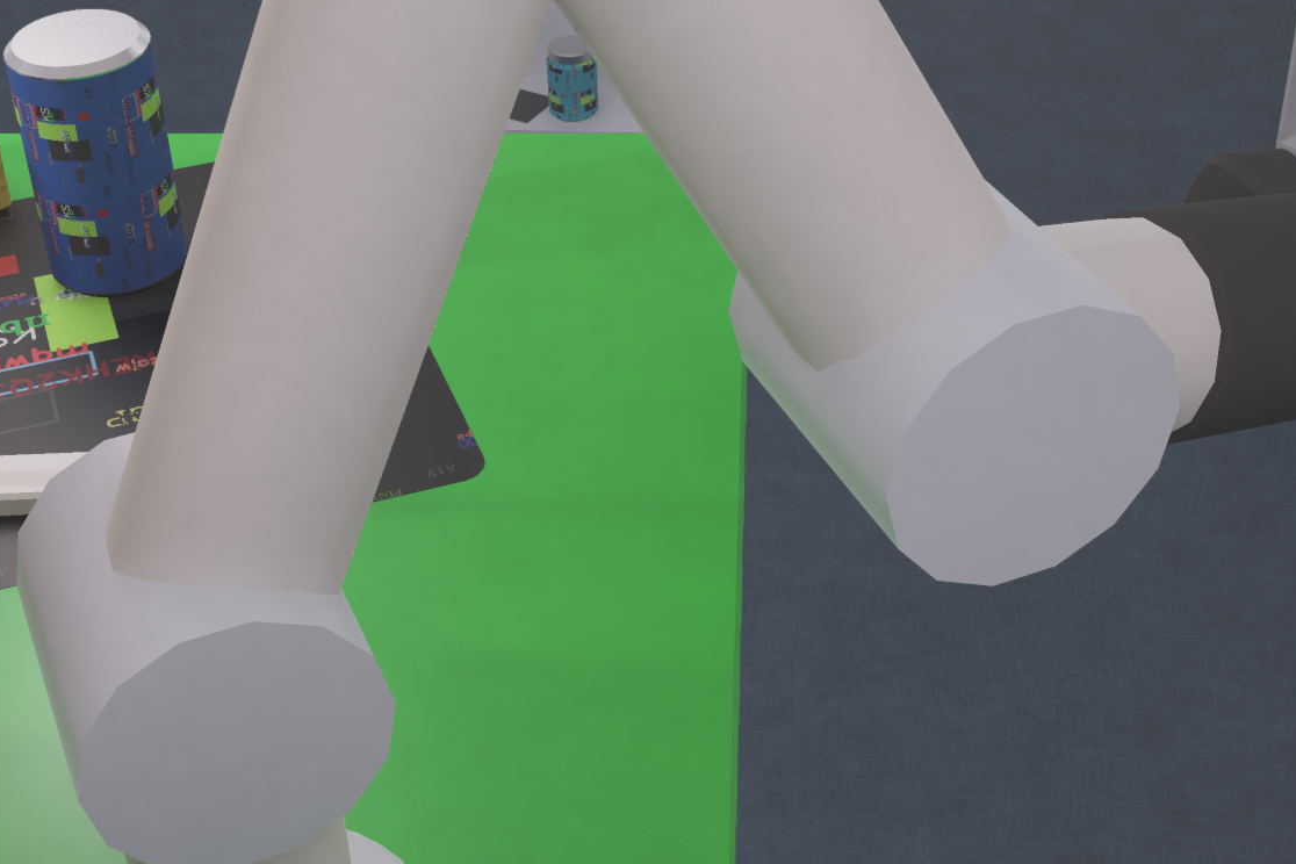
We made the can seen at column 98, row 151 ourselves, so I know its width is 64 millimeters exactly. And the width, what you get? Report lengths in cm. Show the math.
Physical size: about 6.4 cm (given)
There's nothing to calculate: the width is 6.4 cm.
